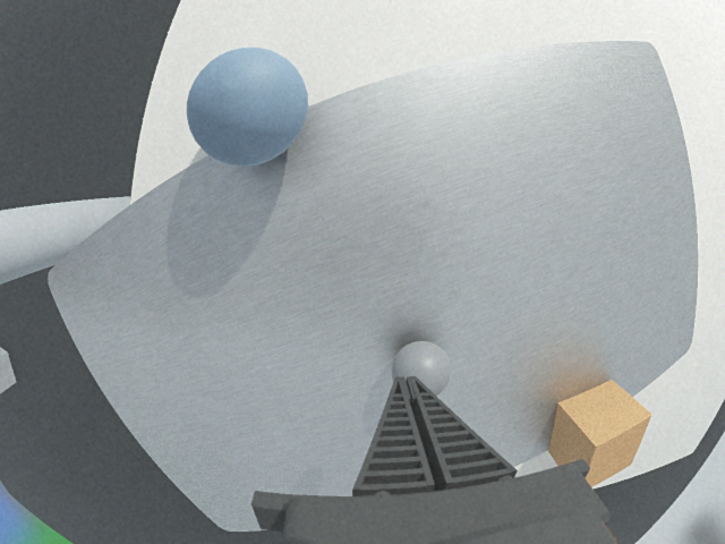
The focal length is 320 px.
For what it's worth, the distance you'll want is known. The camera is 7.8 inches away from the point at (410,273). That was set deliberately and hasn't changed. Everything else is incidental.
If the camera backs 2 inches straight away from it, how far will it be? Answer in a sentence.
Going by the figure you gave, it's 9.8 inches.
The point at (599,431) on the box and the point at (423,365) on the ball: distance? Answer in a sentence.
The segment joining the point at (599,431) on the box and the point at (423,365) on the ball has a length of 6.7 inches.
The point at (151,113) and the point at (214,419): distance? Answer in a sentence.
A straight line from the point at (151,113) to the point at (214,419) would be 9.5 inches long.
